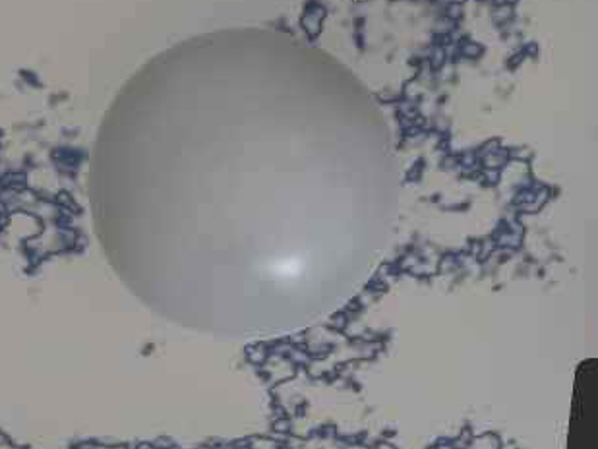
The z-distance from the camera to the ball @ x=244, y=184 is 15.5 cm.
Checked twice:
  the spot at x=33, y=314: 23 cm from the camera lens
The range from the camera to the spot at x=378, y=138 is 16.9 cm.
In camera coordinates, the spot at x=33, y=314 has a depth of 23 cm.
